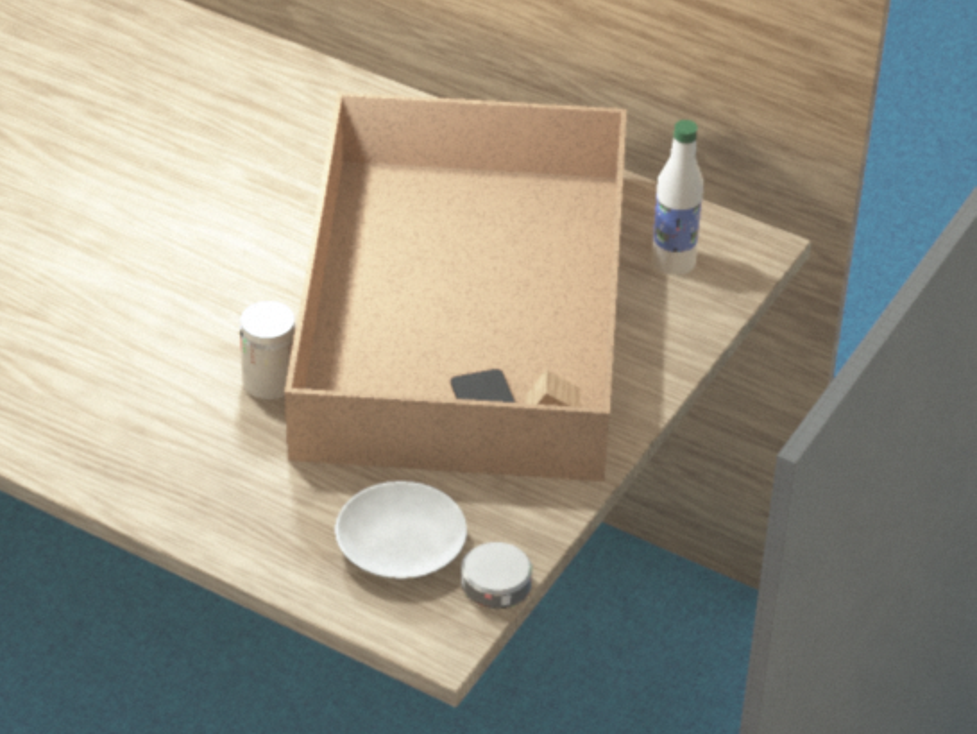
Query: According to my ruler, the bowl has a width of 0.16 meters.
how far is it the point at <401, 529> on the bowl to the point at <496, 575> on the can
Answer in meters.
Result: 0.16 meters
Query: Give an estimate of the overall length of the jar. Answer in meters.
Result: 0.13 meters
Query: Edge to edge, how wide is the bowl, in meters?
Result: 0.16 meters
